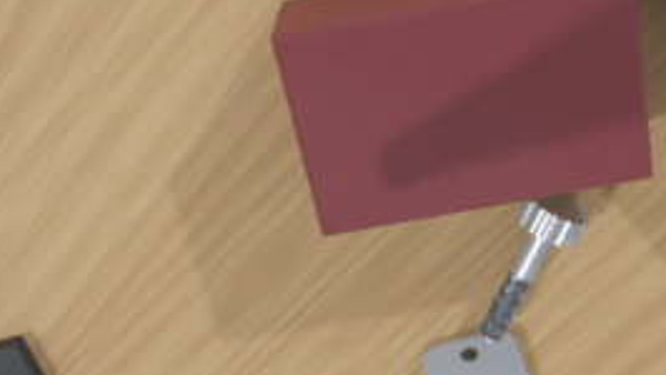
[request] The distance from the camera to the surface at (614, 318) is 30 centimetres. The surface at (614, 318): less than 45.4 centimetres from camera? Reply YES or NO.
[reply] YES.
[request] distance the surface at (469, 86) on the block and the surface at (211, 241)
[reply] I get 9.3 centimetres.
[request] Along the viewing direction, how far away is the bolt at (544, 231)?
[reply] 27 centimetres.
